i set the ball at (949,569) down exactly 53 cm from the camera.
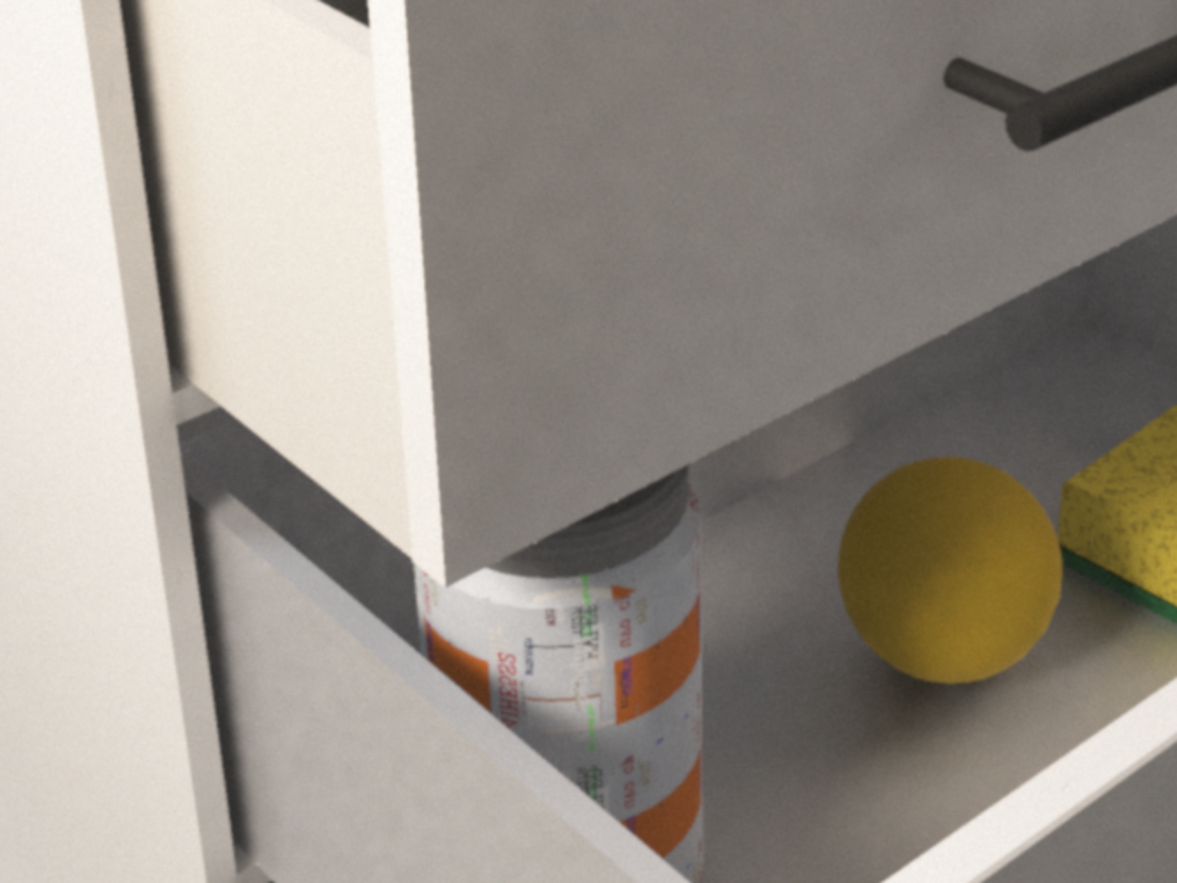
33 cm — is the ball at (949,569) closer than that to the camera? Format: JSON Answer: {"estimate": false}
